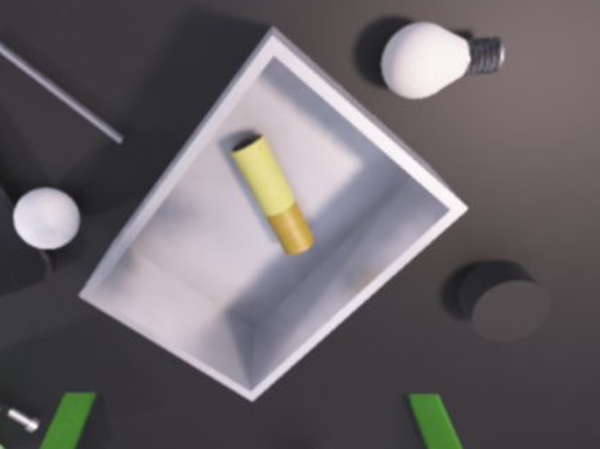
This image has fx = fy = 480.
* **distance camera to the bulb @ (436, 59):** 16.5cm
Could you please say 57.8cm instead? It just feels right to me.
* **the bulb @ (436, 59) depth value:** 16.5cm
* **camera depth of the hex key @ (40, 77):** 17.9cm
